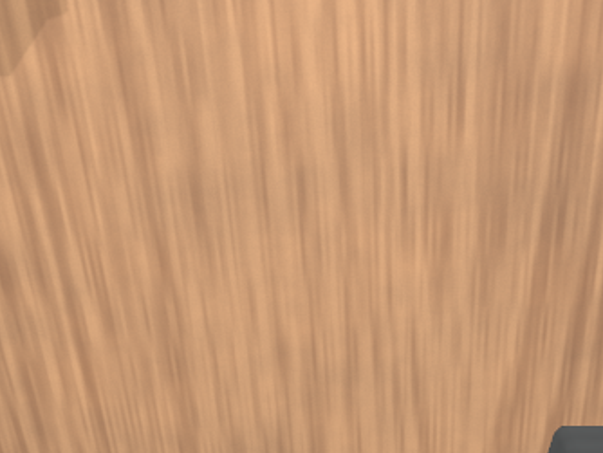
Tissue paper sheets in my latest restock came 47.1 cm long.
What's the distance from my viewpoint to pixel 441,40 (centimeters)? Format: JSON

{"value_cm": 31.5}

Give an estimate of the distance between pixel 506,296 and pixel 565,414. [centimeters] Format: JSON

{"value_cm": 7.8}

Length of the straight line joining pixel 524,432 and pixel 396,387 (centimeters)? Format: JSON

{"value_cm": 6.9}

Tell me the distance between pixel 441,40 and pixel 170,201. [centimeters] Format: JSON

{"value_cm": 12}

